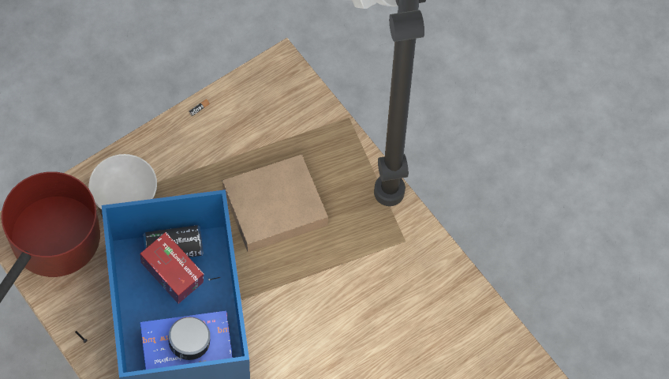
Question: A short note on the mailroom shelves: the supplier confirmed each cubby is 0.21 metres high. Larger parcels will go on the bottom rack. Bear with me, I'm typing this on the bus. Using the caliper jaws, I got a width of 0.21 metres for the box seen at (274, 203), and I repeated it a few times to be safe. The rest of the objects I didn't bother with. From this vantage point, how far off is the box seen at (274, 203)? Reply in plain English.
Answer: Depth: 3.77 metres.

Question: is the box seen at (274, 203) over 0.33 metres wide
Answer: No

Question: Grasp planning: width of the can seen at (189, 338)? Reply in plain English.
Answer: 0.09 metres

